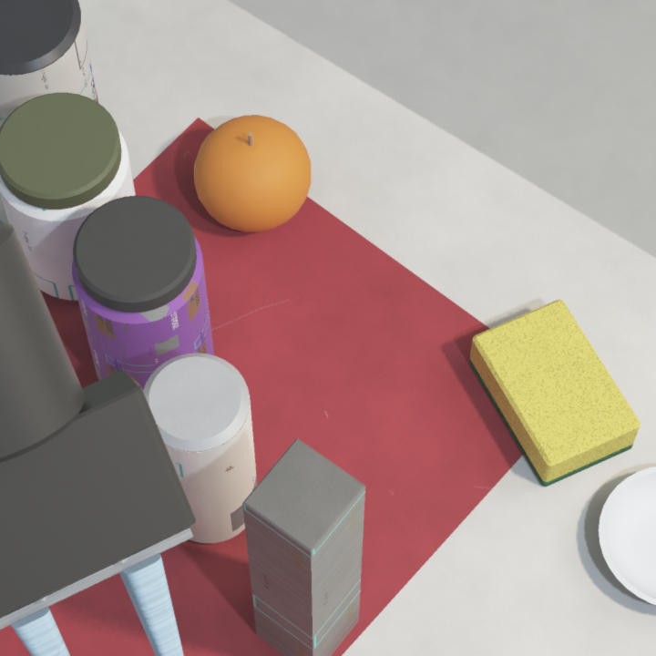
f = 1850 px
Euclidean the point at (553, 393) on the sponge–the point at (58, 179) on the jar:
28.9 cm
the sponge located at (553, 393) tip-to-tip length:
9 cm
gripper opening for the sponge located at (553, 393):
6.1 cm
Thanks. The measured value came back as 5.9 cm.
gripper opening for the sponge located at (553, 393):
5.9 cm
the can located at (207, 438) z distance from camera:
85.3 cm
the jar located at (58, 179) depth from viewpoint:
94.5 cm
